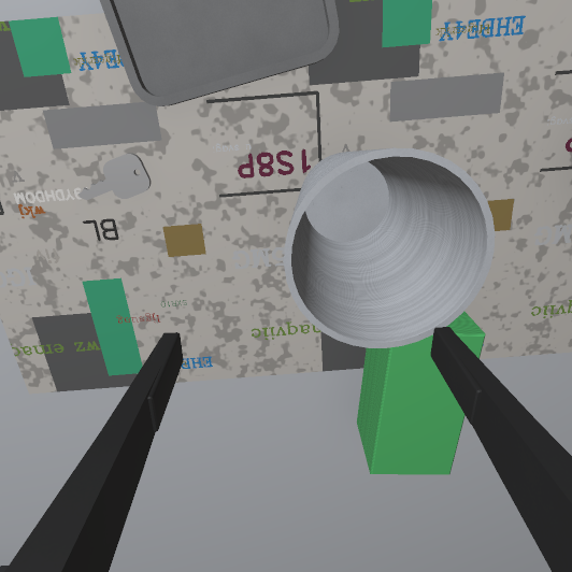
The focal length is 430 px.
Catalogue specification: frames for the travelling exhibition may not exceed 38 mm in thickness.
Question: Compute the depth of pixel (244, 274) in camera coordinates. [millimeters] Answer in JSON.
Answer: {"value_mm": 294}

